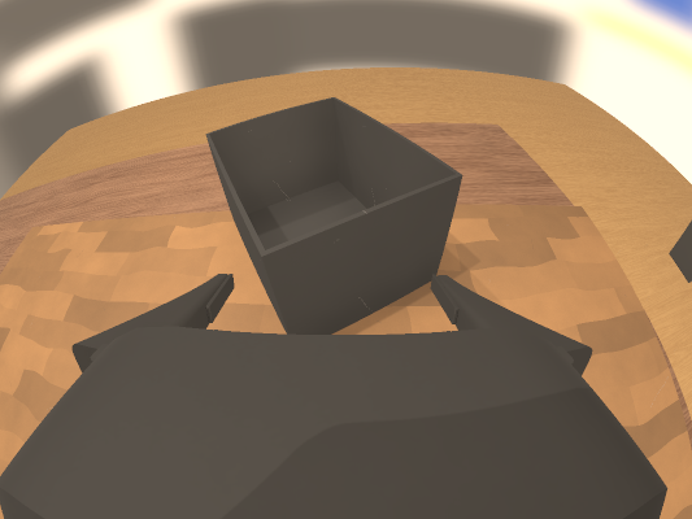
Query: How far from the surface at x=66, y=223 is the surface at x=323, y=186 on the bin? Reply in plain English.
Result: Somewhere around 322 mm.
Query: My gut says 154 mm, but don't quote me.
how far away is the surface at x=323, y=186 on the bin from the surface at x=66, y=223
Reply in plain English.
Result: Just about 322 mm.
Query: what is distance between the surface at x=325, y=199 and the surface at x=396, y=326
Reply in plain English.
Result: It comes to 132 mm.
